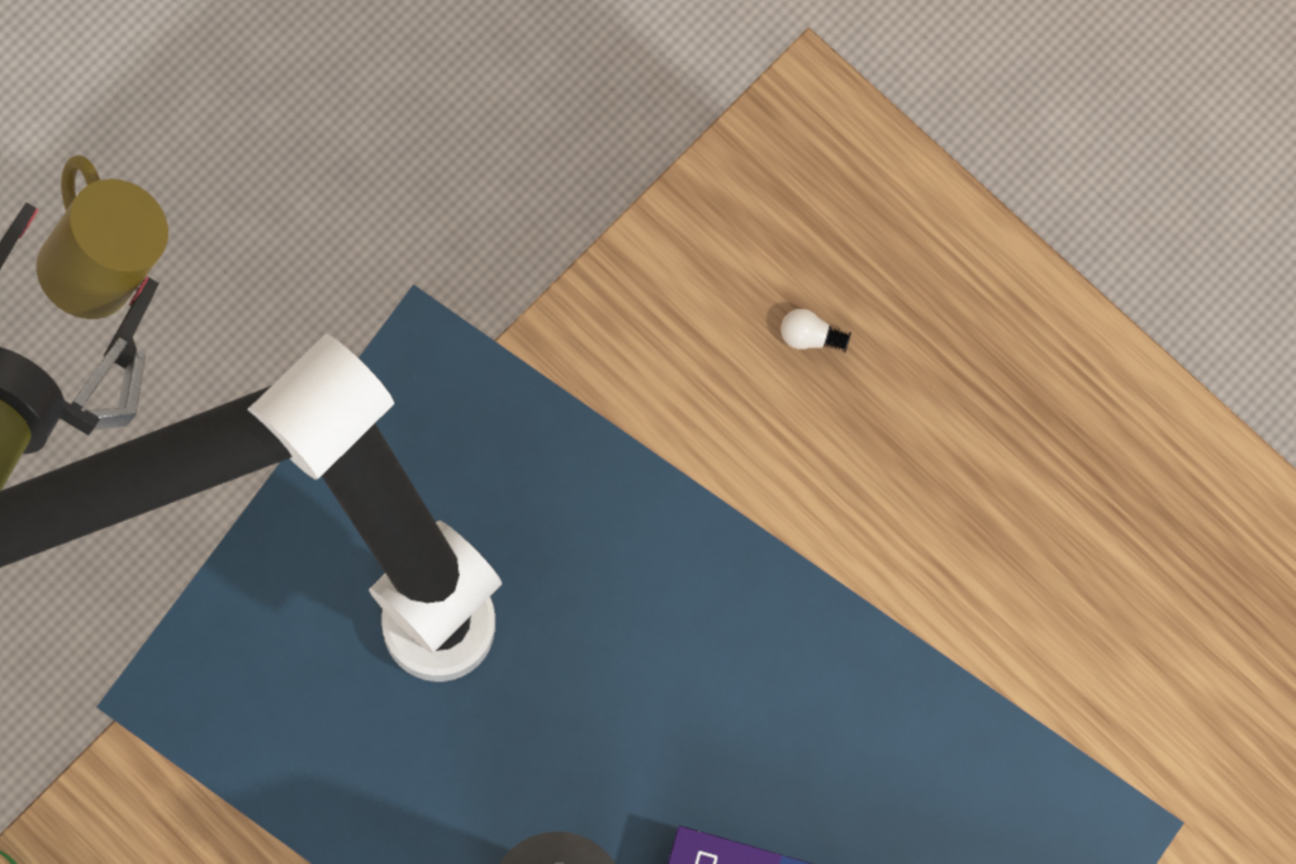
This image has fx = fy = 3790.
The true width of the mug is 0.07 metres.
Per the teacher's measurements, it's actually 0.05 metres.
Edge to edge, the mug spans 0.05 metres.
